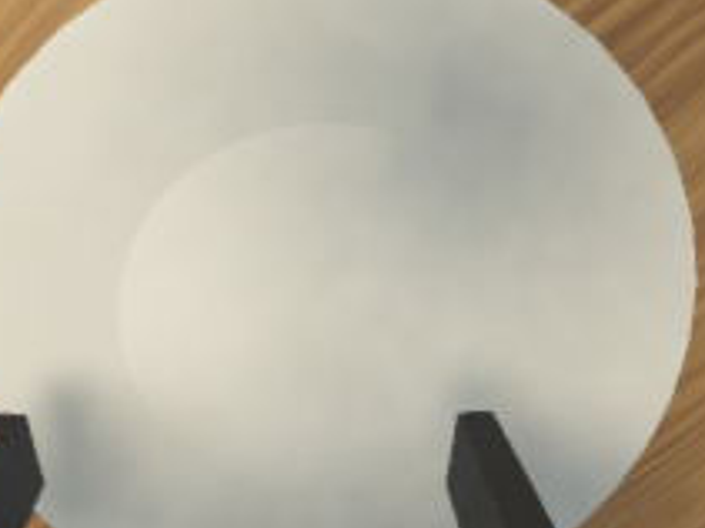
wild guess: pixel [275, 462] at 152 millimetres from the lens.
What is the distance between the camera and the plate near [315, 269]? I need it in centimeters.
~14.6cm

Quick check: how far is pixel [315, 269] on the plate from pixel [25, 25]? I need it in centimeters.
~8.7cm

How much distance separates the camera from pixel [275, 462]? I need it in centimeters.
~16.5cm

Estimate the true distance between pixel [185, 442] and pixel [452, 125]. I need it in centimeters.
~10.4cm

